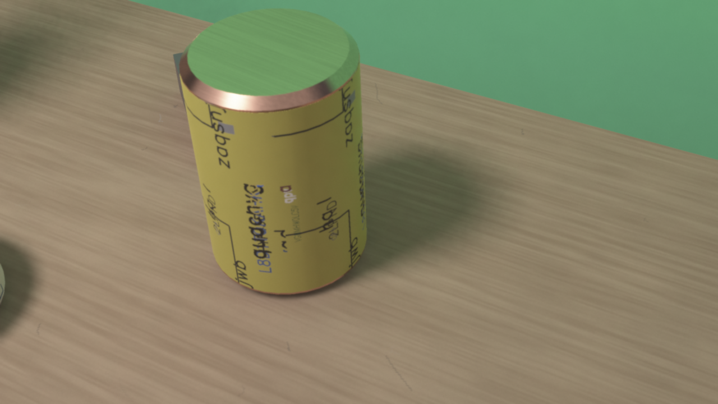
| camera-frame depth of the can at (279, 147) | 37.5 centimetres |
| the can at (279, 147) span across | 7.1 centimetres |
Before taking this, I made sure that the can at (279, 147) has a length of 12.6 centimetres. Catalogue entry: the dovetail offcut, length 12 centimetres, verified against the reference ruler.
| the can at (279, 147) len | 12.6 centimetres |
